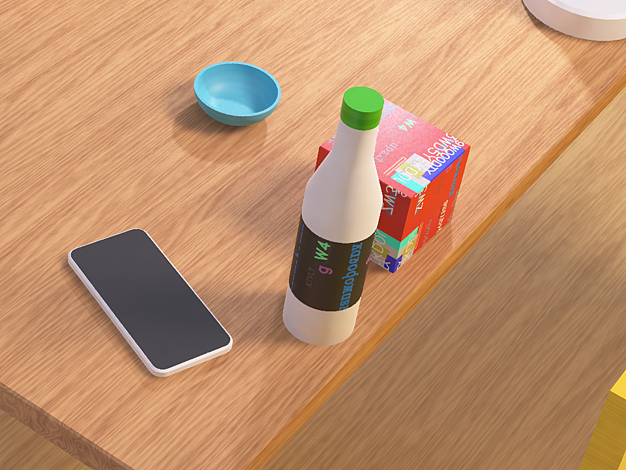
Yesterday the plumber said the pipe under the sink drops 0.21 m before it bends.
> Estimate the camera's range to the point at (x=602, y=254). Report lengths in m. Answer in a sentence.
The point at (x=602, y=254) is at a depth of 2.66 m.
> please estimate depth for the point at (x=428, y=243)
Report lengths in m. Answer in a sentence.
The scene depth at the point at (x=428, y=243) is 1.43 m.
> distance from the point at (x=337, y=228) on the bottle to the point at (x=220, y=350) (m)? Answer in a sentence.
The direct distance between the point at (x=337, y=228) on the bottle and the point at (x=220, y=350) works out to 0.15 m.
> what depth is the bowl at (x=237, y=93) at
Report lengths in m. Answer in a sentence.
The bowl at (x=237, y=93) sits 1.54 m from the camera.
